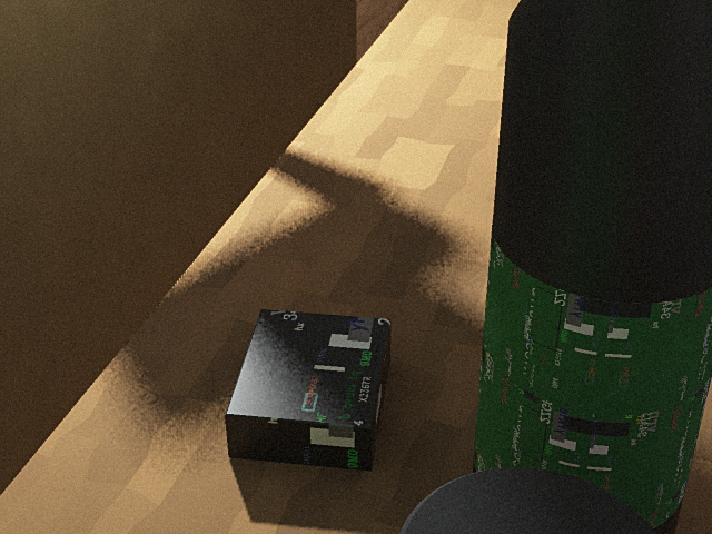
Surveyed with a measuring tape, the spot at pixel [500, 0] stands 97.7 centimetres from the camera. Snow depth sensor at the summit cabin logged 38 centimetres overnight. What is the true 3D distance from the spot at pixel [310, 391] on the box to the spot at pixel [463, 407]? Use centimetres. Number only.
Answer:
7.9
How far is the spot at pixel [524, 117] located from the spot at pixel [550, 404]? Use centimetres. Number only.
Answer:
10.4
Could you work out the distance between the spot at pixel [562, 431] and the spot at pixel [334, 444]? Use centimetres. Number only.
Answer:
13.3
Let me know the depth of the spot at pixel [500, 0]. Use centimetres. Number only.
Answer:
97.7
